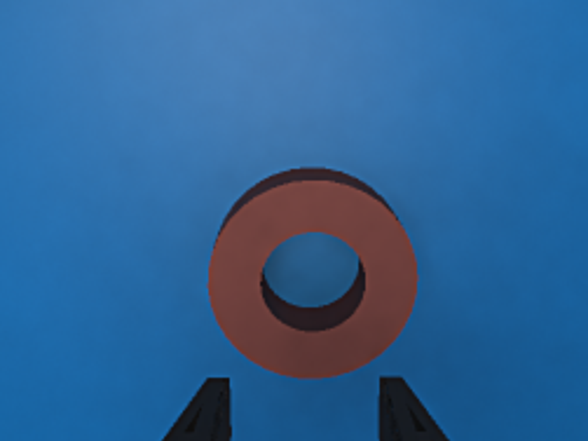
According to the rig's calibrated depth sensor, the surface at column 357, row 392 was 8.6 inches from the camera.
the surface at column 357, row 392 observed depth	8.6 inches
